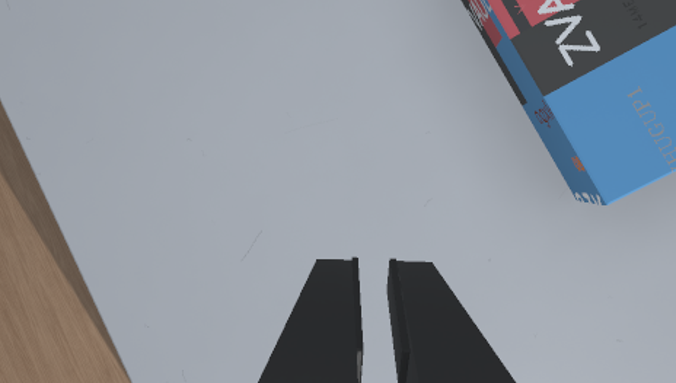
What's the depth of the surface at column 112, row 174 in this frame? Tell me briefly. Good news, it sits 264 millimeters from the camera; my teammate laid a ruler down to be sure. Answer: Using the given value, 264 millimeters.
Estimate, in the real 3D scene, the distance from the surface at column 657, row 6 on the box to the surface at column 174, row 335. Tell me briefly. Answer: Straight line: 240 millimeters.
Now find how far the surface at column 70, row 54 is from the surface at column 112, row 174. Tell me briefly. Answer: Straight line: 62 millimeters.
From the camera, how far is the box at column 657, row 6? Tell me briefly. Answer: The camera is 194 millimeters from the box at column 657, row 6.
